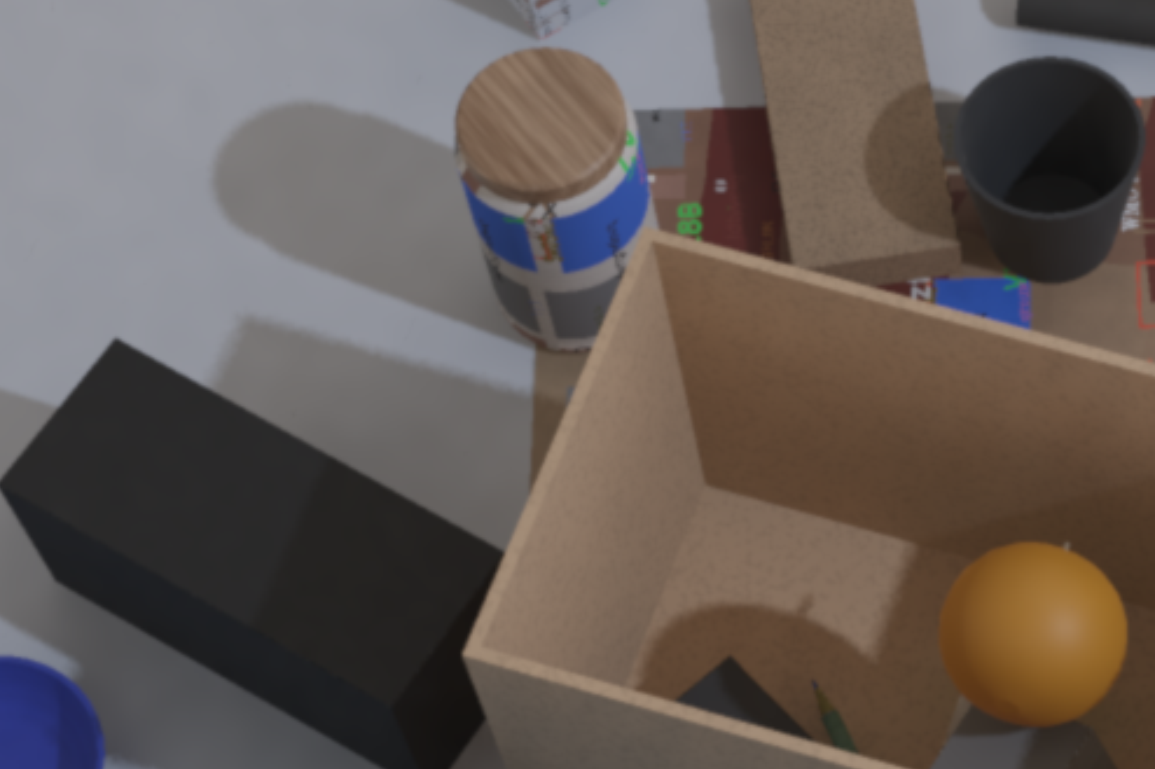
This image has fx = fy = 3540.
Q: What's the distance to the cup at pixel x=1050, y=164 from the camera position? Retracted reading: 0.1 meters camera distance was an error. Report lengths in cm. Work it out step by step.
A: Actual span ≈ 9.1 cm
Opposite edges: (955, 137), (1128, 195)
Span in pixels = √((1128 - 955)² + (195 - 137)²) = 182 px
Depth = focal length · actual span / span in pixels = 3540 · 9.1 / 182 = 177.0 cm
